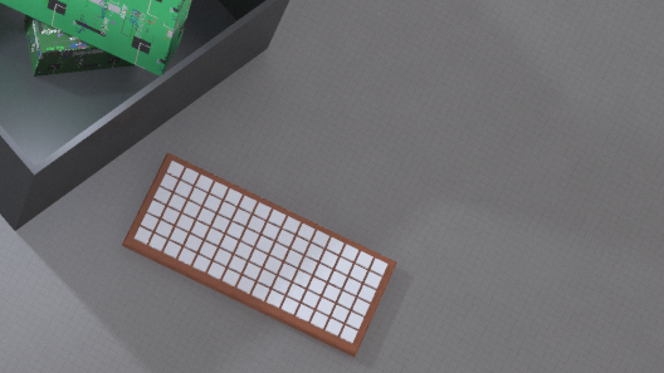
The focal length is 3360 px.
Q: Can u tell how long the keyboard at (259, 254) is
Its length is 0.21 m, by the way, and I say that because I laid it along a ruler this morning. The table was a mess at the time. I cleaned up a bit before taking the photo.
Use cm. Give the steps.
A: Physical span = 21.0 cm (as stated)
Answer: 21.0 cm
